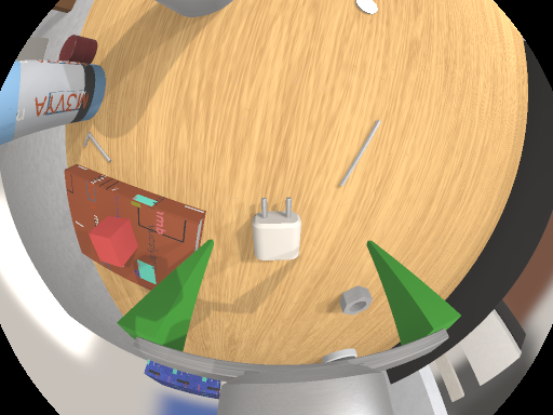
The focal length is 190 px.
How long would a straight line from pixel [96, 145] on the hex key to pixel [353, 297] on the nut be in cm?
34.3cm
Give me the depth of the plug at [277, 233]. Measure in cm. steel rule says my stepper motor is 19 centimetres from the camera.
14.2cm
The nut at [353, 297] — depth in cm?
20.4cm
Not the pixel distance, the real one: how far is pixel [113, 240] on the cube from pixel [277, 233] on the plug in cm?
14cm
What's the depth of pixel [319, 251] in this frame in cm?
18.5cm
